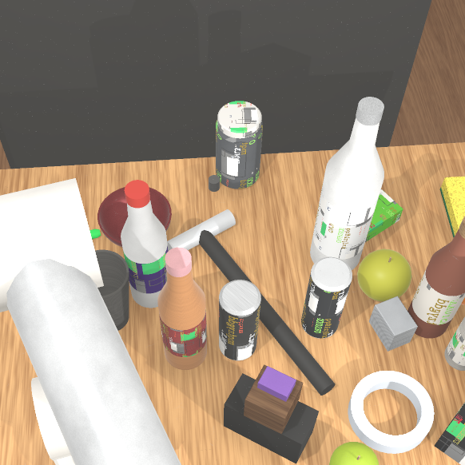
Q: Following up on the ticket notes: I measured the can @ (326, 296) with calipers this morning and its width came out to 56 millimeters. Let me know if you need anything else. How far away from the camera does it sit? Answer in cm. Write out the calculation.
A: Real size ≈ 5.6 cm, as given
Edge pixels: (307, 292), (345, 303)
Size in the image = √((345 - 307)² + (303 - 292)²) = 40 px
Focal length ≈ 730 px
Distance from the camera = focal length × real size / size in the image = 730 × 5.6 / 40 = 102.2 cm
